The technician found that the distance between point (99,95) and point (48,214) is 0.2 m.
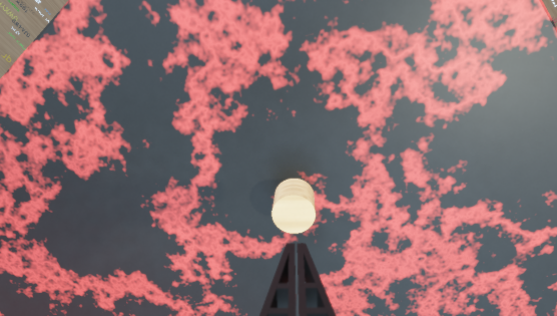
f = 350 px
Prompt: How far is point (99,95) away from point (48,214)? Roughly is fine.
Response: 0.2 m

